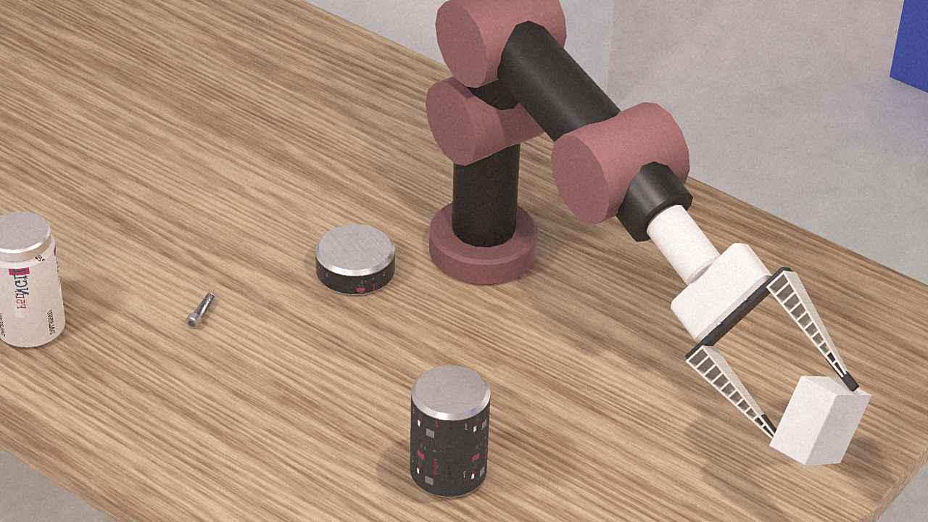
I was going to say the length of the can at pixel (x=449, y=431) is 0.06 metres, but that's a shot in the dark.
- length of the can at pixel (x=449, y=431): 0.13 metres
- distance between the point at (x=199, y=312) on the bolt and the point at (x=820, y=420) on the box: 0.69 metres
